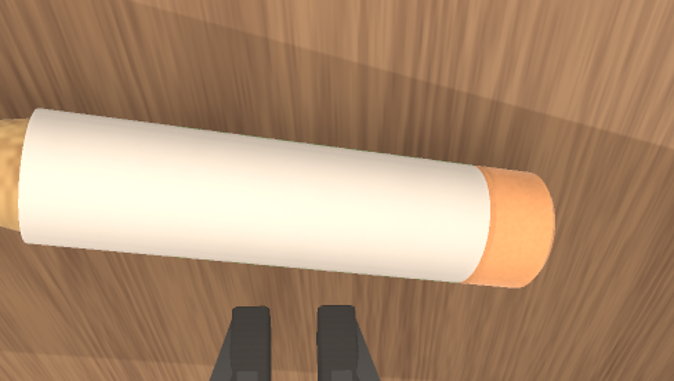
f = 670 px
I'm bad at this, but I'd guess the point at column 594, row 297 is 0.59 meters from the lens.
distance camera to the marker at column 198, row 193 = 0.088 meters
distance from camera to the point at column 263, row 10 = 0.088 meters
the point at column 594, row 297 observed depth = 0.144 meters
